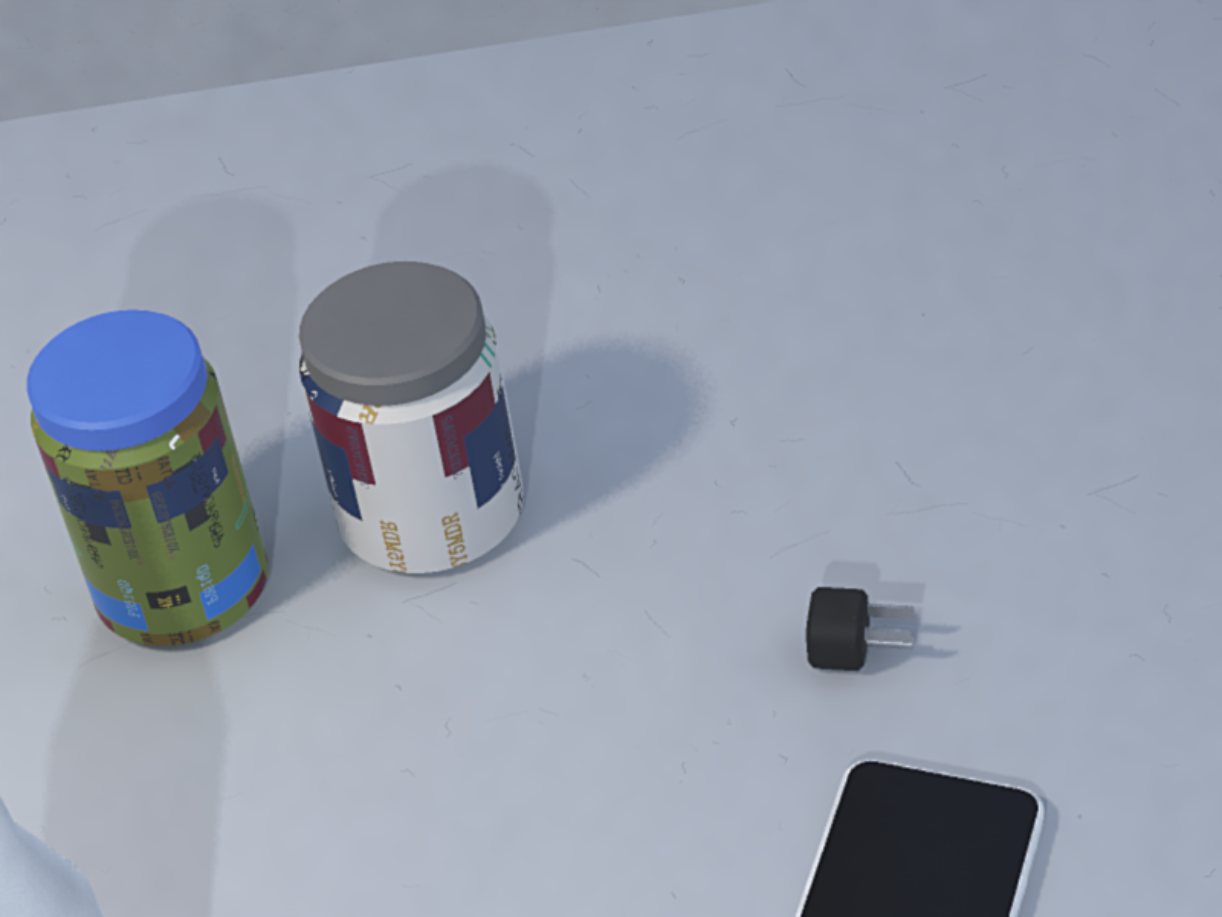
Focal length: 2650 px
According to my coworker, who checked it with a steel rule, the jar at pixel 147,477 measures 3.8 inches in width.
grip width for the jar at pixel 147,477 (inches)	3.8
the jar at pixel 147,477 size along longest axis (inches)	7.4
